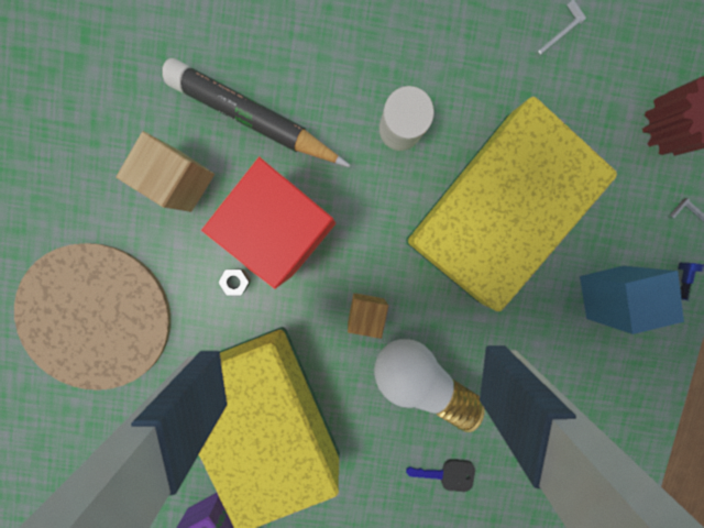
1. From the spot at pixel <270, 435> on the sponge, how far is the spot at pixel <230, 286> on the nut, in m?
Roughly 0.097 m.
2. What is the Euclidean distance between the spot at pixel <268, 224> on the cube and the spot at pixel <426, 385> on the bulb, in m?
Roughly 0.127 m.
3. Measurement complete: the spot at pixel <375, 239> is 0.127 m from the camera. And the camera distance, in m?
0.127 m.
